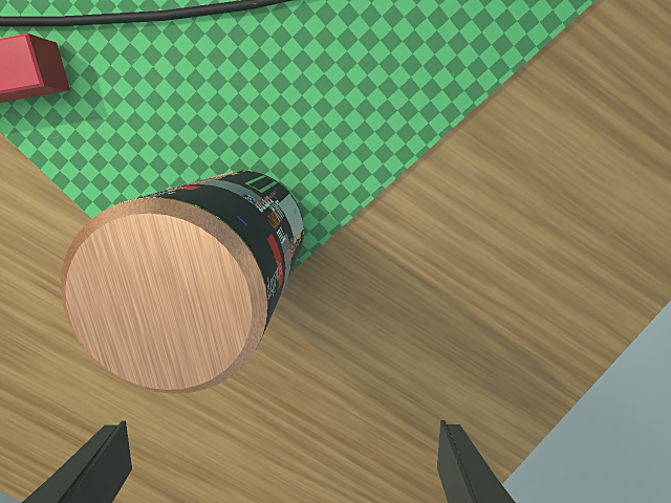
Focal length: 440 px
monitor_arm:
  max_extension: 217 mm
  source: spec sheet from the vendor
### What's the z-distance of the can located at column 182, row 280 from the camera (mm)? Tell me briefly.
Its depth is about 133 mm.

